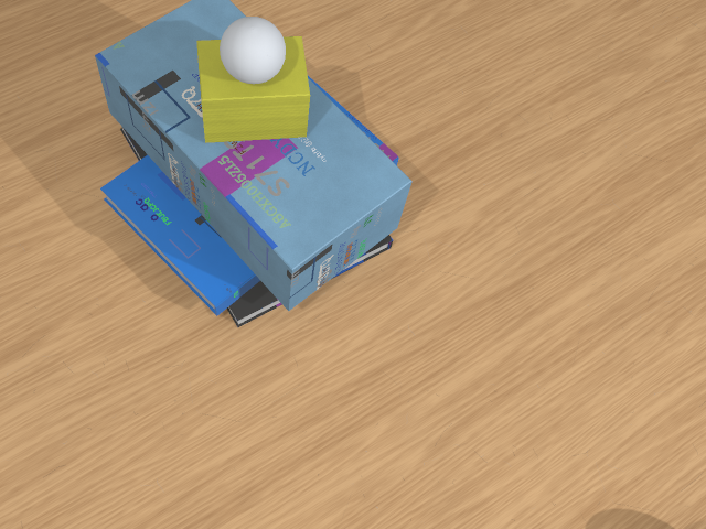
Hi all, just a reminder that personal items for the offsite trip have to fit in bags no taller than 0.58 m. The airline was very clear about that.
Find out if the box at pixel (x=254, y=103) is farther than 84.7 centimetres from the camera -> nope
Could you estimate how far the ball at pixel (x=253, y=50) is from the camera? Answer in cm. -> Its depth is about 54.2 centimetres.
